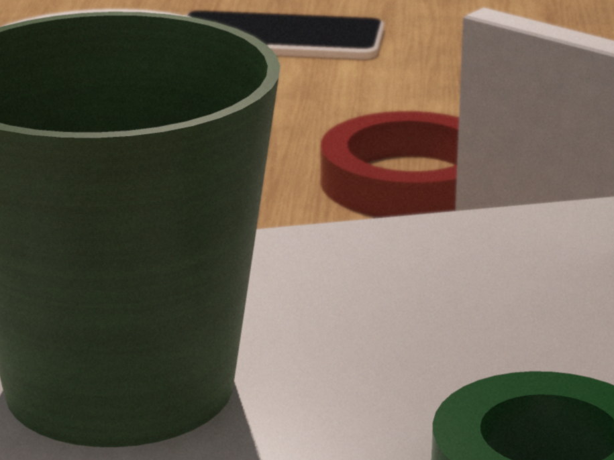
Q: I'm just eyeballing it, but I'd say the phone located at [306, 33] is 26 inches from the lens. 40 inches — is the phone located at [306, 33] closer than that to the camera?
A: no
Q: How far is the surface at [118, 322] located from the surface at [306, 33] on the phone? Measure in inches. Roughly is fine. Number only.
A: 36
